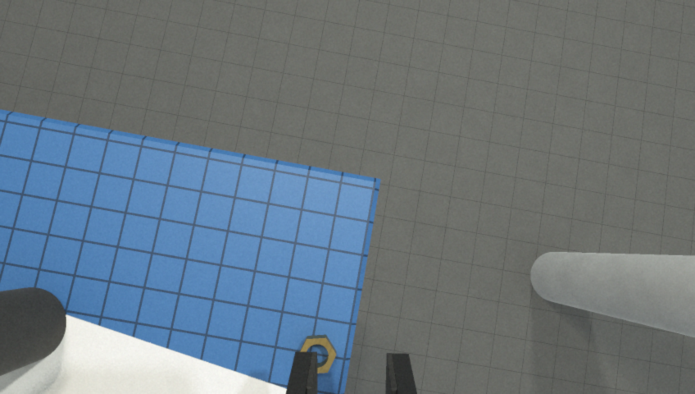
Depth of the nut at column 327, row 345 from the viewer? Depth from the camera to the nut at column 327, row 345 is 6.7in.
6.7in.

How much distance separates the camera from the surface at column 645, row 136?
About 33.5in.

